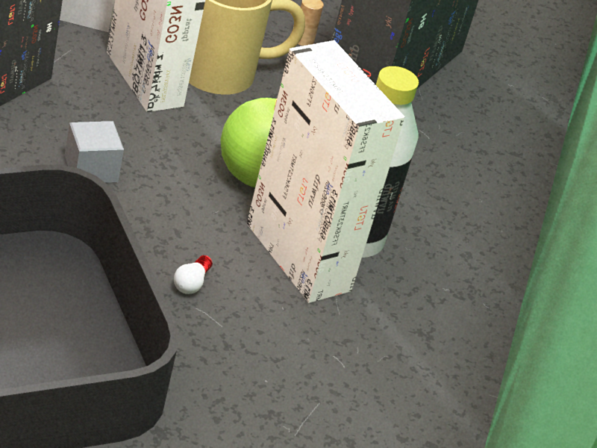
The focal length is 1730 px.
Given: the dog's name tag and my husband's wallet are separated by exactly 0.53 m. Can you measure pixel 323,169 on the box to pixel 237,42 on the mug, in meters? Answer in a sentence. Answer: A straight line from pixel 323,169 on the box to pixel 237,42 on the mug would be 0.24 m long.
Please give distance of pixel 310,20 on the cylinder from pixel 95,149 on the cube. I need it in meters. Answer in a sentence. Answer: The direct distance between pixel 310,20 on the cylinder and pixel 95,149 on the cube works out to 0.3 m.
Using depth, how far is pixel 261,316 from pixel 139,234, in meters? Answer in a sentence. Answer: Pixel 261,316 and pixel 139,234 are 0.12 m apart.
